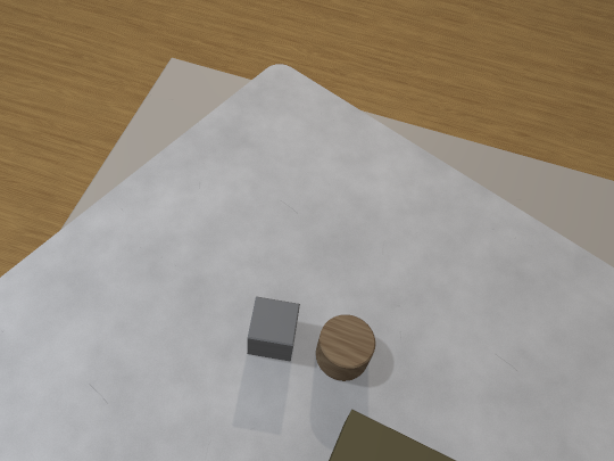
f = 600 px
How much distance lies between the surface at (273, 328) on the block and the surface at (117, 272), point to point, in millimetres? 144 mm
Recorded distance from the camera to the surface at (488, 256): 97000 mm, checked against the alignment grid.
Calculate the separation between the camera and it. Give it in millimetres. Roughly 526 mm. The 97000 mm figure must have the wrong number or unit.
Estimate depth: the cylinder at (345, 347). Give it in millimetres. 436 mm
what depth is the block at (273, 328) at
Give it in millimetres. 436 mm
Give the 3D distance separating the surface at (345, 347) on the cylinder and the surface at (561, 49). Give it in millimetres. 1562 mm
